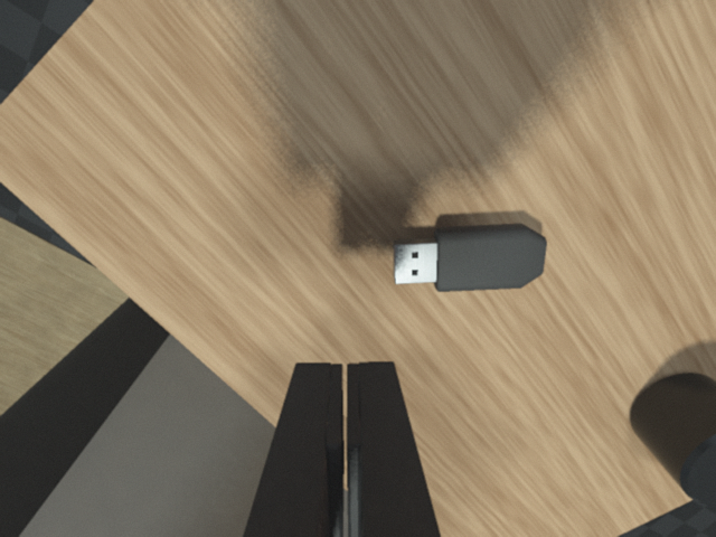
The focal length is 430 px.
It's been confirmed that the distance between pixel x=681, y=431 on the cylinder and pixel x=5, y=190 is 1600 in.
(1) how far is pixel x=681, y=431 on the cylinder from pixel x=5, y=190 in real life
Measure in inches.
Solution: 1600 in can't be right. It looks like about 8.1 in.
